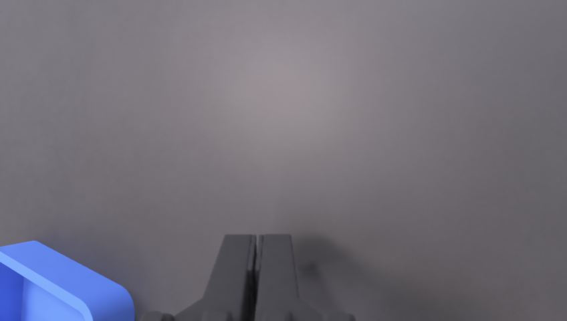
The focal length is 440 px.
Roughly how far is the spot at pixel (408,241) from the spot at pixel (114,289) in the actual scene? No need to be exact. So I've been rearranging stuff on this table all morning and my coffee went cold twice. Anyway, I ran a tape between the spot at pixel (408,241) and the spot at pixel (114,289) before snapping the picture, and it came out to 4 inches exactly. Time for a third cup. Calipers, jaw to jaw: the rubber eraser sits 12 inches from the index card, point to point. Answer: I get 4 inches.
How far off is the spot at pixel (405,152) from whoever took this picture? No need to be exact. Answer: 4 inches from the camera.
